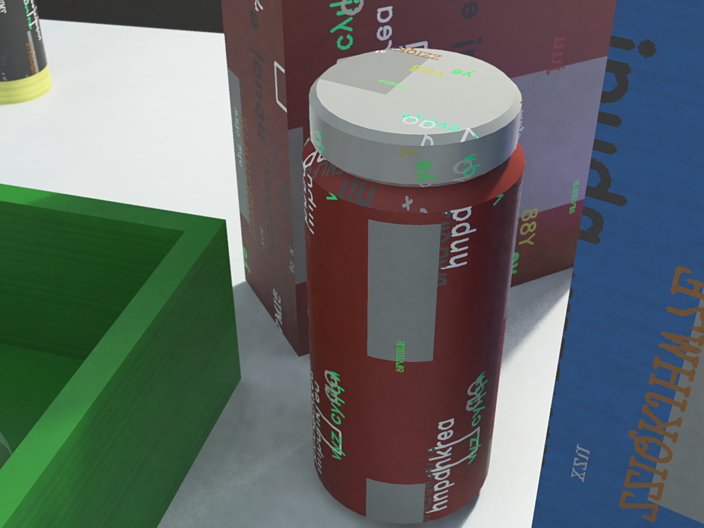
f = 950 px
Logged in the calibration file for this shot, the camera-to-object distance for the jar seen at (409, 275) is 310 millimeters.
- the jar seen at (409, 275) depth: 310 millimeters.
